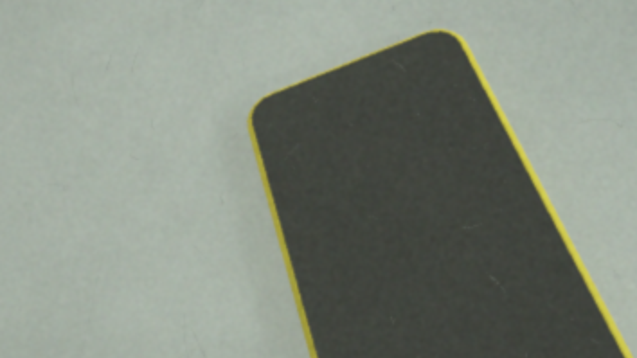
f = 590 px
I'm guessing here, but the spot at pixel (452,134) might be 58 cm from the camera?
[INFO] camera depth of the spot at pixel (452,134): 16.1 cm.
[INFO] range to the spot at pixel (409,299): 14.4 cm.
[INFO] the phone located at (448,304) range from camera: 14.1 cm.
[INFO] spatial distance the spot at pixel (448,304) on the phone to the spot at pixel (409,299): 0.9 cm.
